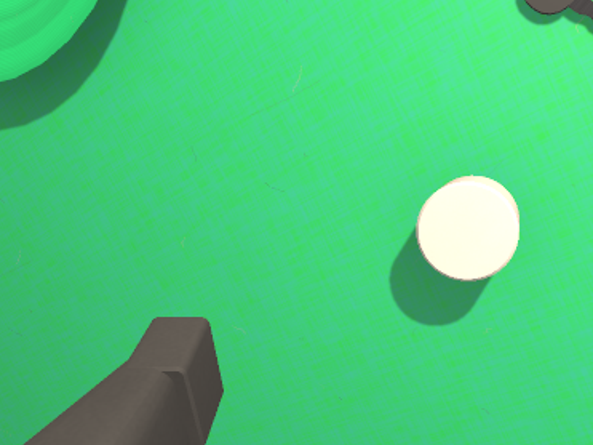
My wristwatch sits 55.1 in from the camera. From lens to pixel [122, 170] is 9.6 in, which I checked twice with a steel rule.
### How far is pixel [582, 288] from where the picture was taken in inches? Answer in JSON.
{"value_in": 6.7}

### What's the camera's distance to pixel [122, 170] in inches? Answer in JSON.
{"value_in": 9.6}

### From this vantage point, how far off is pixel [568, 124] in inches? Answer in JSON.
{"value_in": 6.5}

